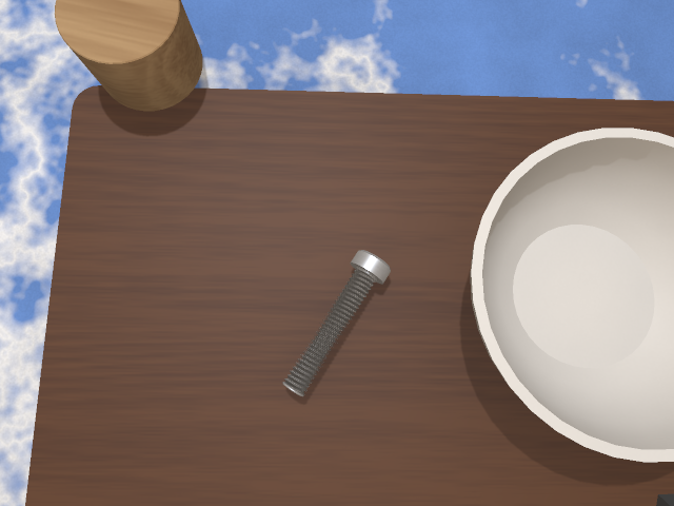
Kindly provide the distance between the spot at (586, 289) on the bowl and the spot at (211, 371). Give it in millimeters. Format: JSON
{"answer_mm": 124}
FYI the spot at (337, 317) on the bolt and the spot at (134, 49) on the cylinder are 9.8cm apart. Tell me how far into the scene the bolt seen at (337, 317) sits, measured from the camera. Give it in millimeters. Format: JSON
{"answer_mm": 148}
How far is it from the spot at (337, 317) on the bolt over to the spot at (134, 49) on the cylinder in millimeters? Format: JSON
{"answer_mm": 98}
